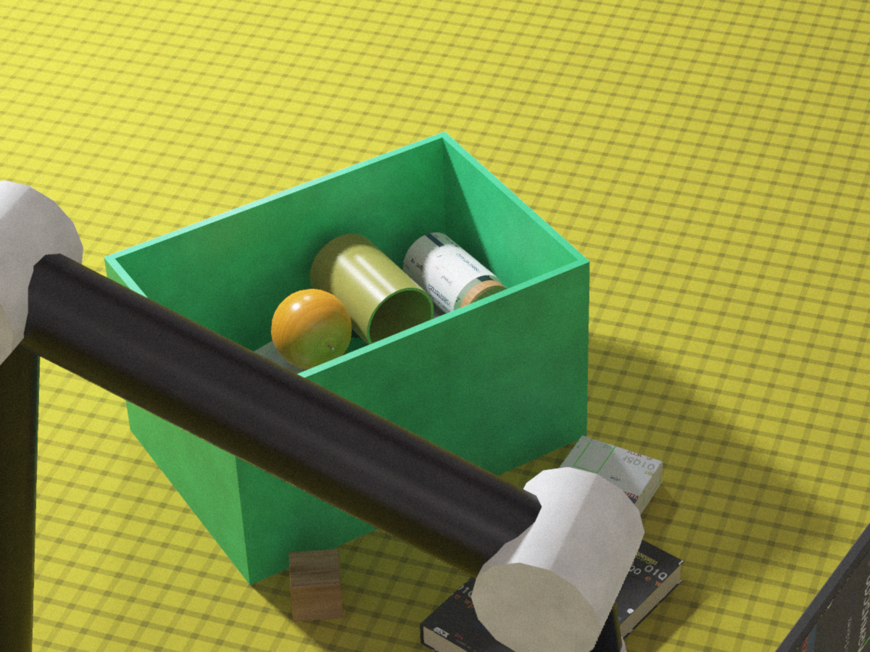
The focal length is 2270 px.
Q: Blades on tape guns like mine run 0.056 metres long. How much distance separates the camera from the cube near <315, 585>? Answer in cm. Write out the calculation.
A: True size ≈ 4.6 cm
Edge pixels: (290, 587), (341, 583)
Size in the image = √((341 − 290)² + (587 − 583)²) = 51 px
Depth = focal length × true size ÷ size in the image = 2270 × 4.6 ÷ 51 = 204.7 cm
